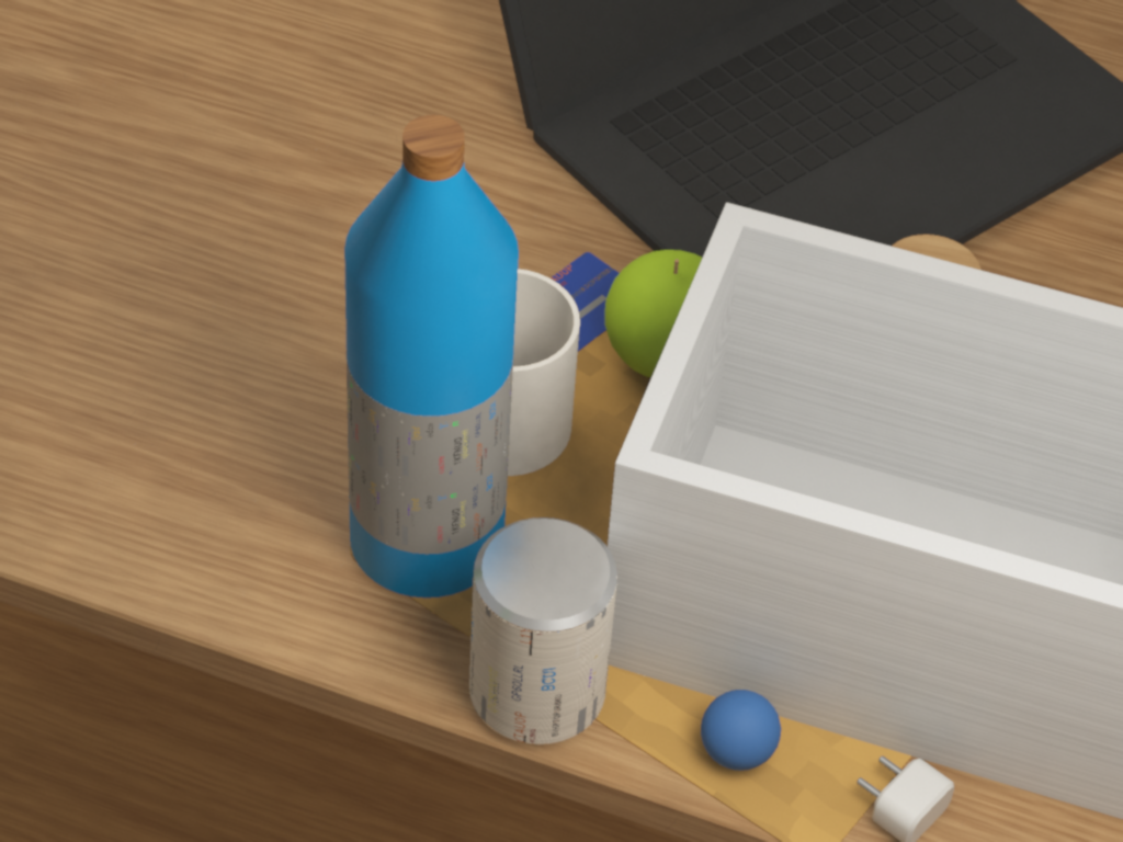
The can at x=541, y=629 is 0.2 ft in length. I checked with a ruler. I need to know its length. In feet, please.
0.2 ft

